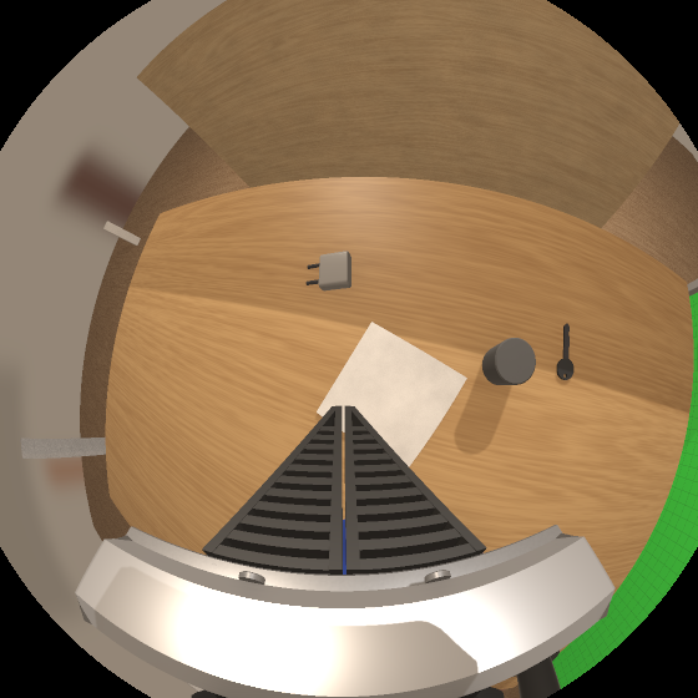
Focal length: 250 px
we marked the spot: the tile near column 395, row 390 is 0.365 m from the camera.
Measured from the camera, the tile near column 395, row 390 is 0.365 m away.
